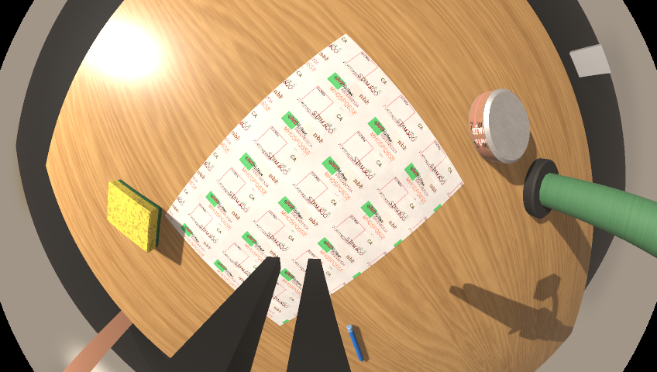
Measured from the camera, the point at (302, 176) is 8.3 inches away.
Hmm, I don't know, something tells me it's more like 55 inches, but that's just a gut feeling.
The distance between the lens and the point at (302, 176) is 8.3 inches.
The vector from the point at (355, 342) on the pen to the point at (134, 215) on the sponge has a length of 13.4 inches.
